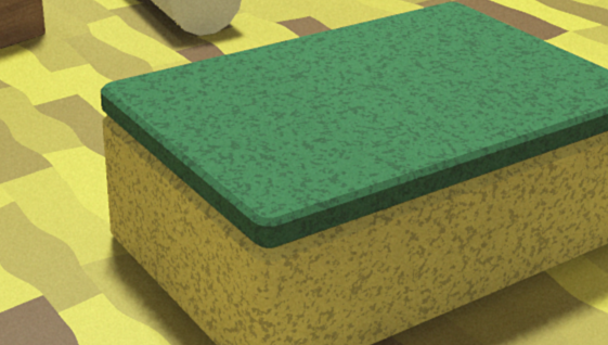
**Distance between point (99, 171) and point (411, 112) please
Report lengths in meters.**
Around 0.088 metres.

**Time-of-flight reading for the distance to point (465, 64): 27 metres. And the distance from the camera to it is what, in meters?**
I think there's been a mix-up: it looks like 0.227 metres, not 27 metres.

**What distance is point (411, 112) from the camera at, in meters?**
Its depth is about 0.205 metres.

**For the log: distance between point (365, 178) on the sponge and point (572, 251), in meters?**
Around 0.065 metres, point to point.

